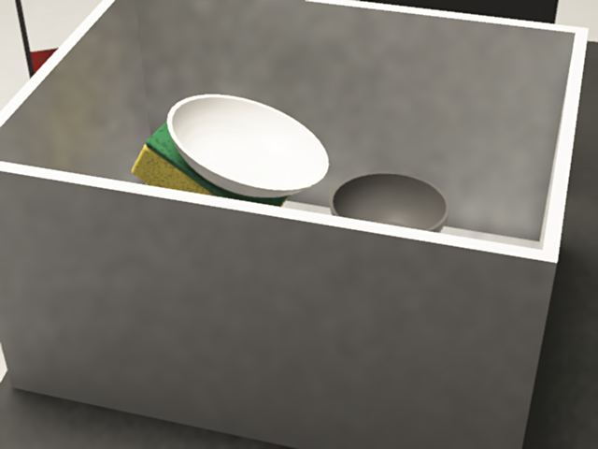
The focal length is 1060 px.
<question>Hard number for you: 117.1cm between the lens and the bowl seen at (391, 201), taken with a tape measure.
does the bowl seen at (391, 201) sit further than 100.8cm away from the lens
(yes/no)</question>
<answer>yes</answer>
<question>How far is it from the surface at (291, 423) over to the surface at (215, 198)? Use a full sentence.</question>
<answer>Between the surface at (291, 423) and the surface at (215, 198), the distance is 24.5cm.</answer>
